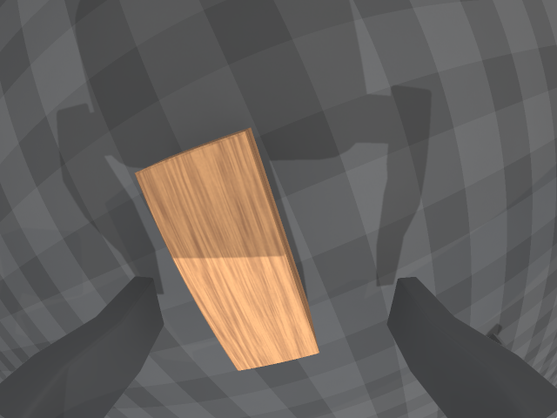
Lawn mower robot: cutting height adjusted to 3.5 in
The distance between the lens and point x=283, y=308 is 3.2 in.
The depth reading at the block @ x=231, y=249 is 2.9 in.
